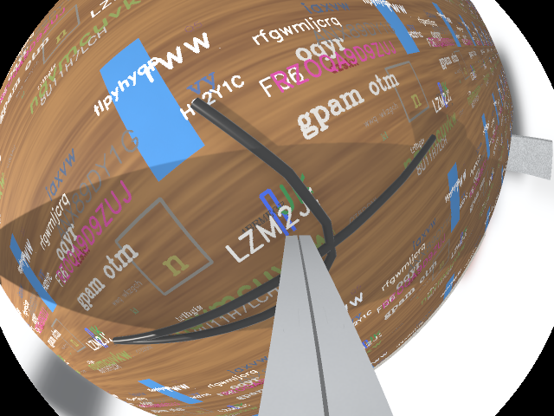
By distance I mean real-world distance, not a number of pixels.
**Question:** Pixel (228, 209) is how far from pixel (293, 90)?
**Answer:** 7 cm.

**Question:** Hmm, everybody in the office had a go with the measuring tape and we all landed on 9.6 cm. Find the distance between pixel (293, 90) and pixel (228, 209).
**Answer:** 9.6 cm.

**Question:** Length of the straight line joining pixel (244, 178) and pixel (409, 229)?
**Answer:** 19.2 cm.

